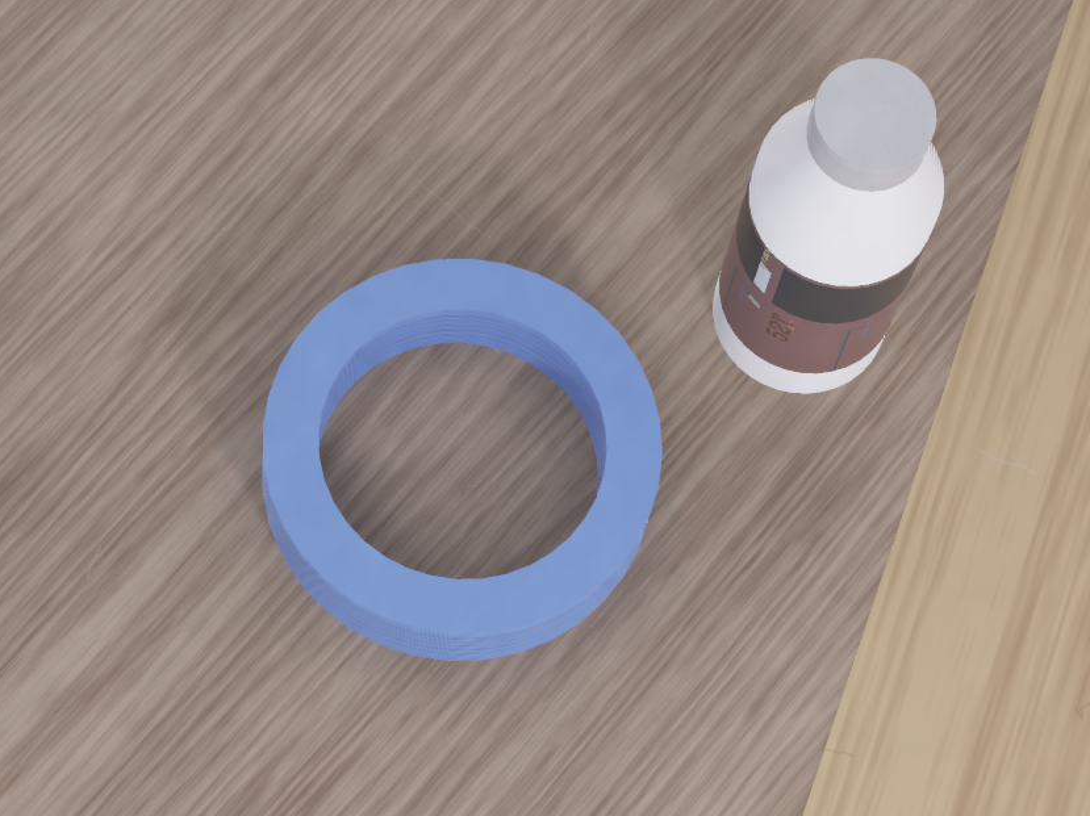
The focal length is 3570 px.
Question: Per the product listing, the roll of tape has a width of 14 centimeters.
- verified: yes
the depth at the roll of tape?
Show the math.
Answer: Actual span = 14.0 cm (your figure)
Opposite edges: (268, 395), (645, 521)
Span in pixels = √((645 - 268)² + (521 - 395)²) = 397 px
Depth = focal length · actual span / span in pixels = 3570 · 14.0 / 397 = 125.9 cm
